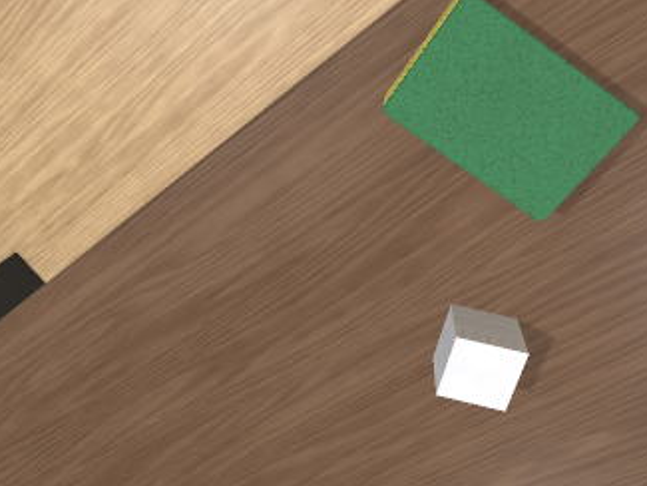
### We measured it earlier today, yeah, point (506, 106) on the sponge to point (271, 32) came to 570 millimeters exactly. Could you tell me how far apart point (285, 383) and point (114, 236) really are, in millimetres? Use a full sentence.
The direct distance between point (285, 383) and point (114, 236) works out to 120 millimeters.

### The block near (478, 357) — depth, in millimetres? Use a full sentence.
The range from the camera to the block near (478, 357) is 291 millimeters.

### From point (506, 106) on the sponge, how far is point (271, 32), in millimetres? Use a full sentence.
The direct distance between point (506, 106) on the sponge and point (271, 32) works out to 570 millimeters.

